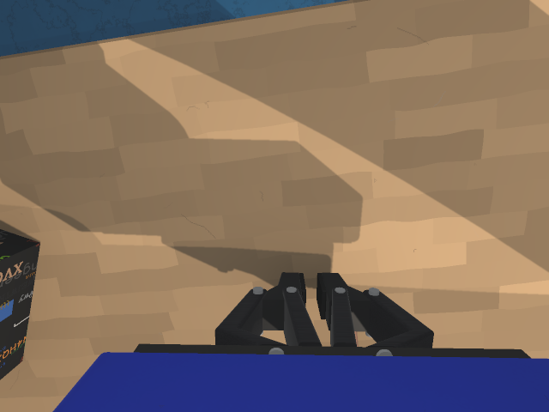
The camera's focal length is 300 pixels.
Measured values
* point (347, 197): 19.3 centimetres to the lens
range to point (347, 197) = 19.3 centimetres
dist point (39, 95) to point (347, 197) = 20.5 centimetres
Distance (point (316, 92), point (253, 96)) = 3.7 centimetres
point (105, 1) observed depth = 109.7 centimetres
